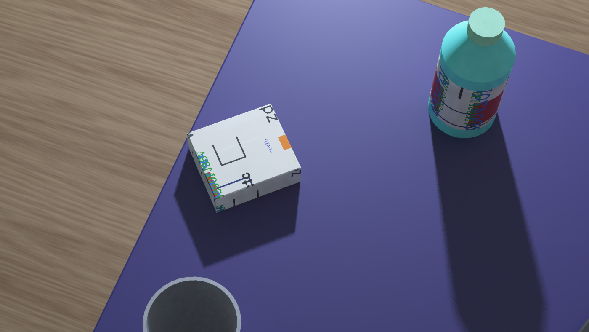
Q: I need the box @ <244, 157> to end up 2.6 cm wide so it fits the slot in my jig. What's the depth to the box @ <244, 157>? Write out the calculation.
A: True size ≈ 8.4 cm
Endpoints: (200, 173), (288, 141)
Apparent size = √((288 - 200)² + (173 - 141)²) = 94 px
Focal length ≈ 1180 px
Distance from the camera = focal length · true size / apparent size = 1180 · 8.4 / 94 = 105.4 cm
